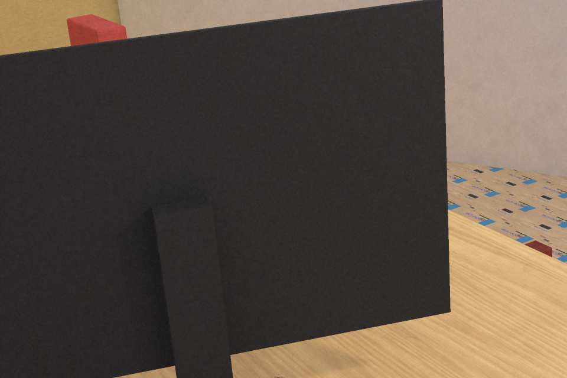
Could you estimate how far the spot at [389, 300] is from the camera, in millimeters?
996
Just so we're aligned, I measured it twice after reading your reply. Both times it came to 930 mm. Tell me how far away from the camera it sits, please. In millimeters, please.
930
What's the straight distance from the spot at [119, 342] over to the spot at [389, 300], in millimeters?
265
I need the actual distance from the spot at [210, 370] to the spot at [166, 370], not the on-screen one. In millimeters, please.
209
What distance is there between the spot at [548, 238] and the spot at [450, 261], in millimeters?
2038
